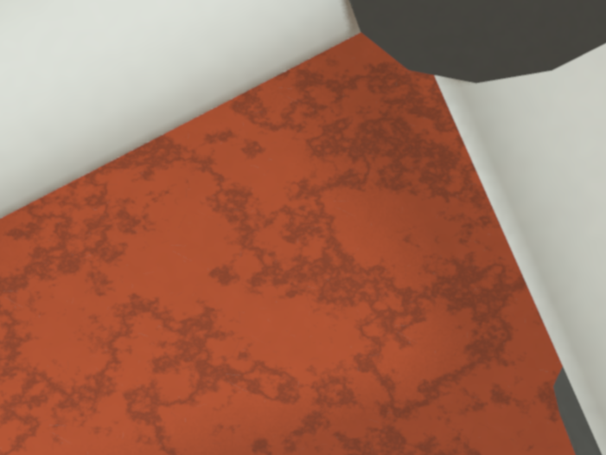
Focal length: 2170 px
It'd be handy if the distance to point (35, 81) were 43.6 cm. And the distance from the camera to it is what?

58.1 cm

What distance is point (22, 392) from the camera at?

181.5 cm

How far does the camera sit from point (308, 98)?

203.9 cm

